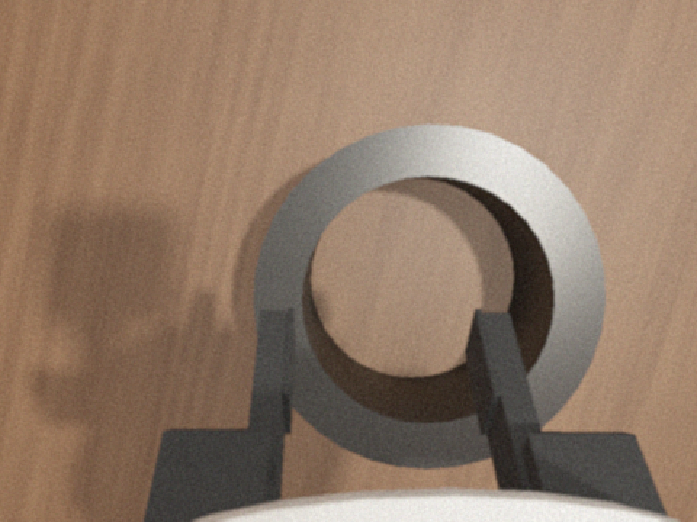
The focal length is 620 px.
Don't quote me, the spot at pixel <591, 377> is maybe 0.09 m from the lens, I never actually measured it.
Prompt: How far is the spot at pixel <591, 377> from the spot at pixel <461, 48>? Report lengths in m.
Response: 0.133 m.

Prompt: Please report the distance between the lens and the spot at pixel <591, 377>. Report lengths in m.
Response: 0.241 m.

